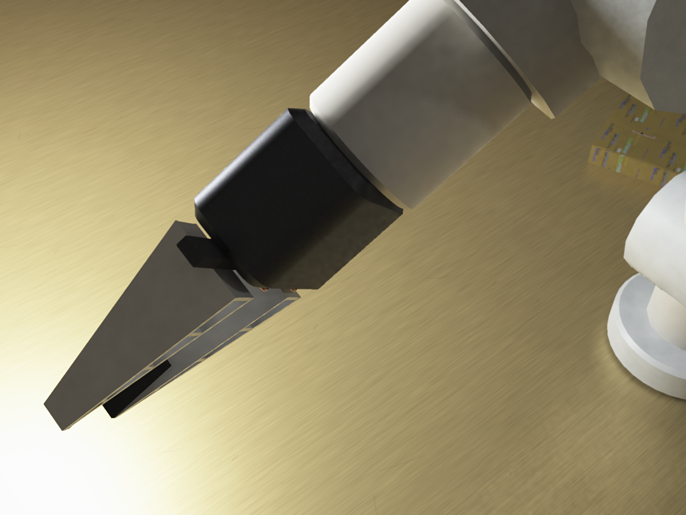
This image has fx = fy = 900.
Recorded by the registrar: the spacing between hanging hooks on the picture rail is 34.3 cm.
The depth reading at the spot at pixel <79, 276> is 91.9 cm.
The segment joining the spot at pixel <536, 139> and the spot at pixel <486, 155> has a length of 7.1 cm.
